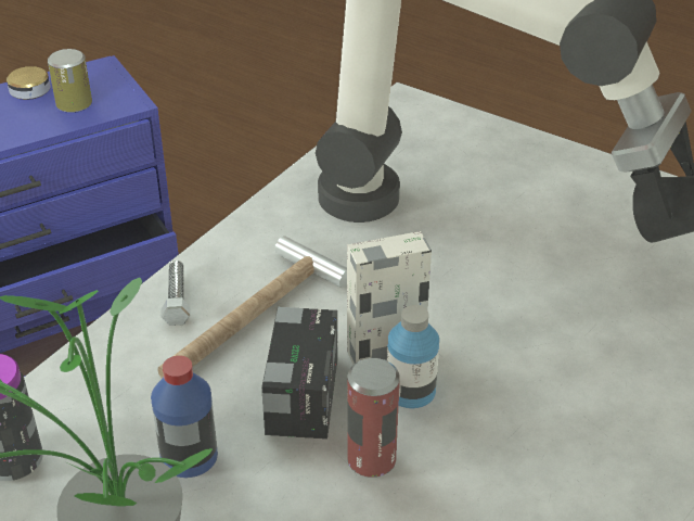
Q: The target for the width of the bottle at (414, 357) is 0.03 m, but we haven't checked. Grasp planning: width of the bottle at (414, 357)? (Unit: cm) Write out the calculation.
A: Depth ≈ 123.1 cm
Opposite edges: (387, 356), (437, 356)
Size in pixels = 437 - 387 = 50 px
Focal length ≈ 1110 px
Real size = depth · size in pixels / focal length = 123.1 · 50 / 1110 = 5.5 cm
